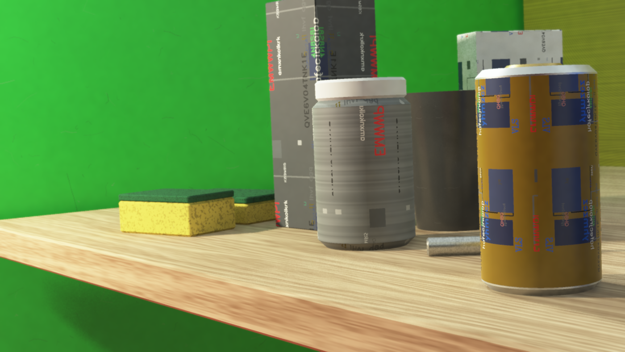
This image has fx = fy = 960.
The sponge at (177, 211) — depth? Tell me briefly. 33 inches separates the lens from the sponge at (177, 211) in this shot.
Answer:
Based on your figure, 33 inches.
